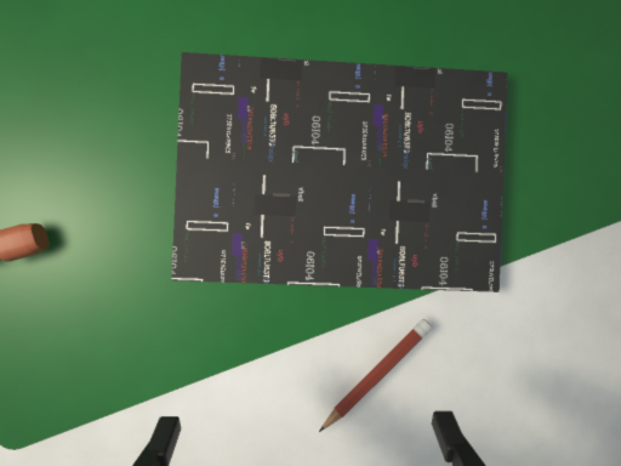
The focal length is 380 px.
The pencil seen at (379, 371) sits 0.206 m from the camera.
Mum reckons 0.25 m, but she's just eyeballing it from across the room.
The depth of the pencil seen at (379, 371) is 0.206 m.
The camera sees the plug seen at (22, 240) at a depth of 0.191 m.
